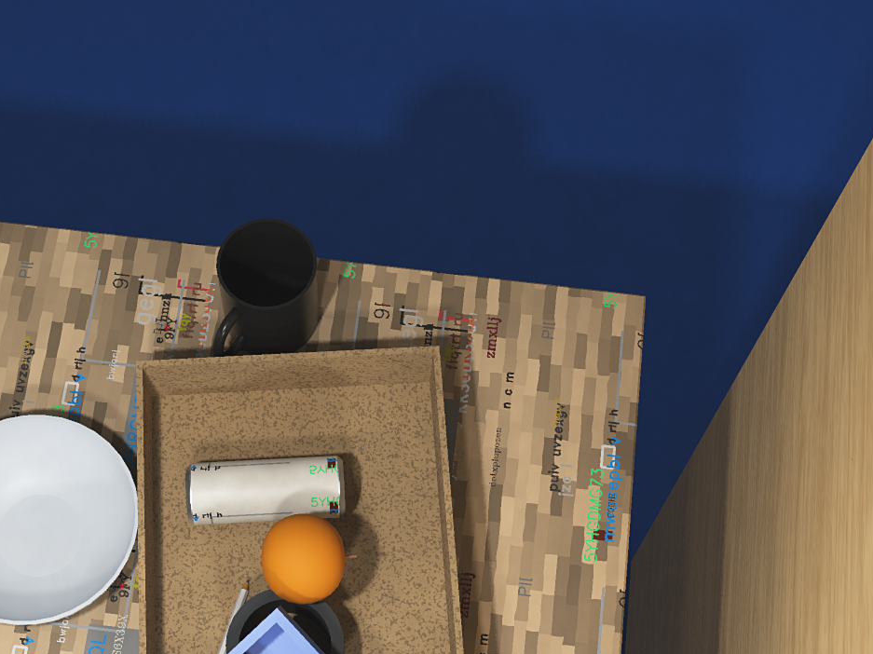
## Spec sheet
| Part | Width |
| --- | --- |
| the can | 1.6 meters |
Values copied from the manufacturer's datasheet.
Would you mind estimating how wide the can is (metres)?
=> I think there's been a mix-up: it looks like 0.05 meters, not 1.6 meters.
